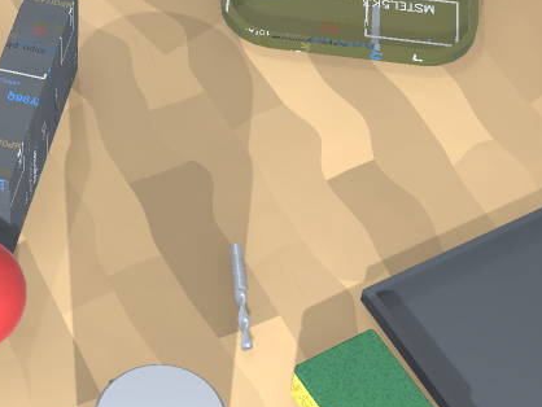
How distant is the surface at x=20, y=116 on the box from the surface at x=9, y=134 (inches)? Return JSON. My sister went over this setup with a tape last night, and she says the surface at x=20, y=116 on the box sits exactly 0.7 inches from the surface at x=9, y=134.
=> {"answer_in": 0.7}
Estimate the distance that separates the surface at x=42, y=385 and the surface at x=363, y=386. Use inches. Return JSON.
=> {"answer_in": 8.6}
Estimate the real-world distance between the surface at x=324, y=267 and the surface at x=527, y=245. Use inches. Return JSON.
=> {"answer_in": 6.1}
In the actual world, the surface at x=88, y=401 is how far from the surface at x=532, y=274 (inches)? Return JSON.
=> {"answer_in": 13.4}
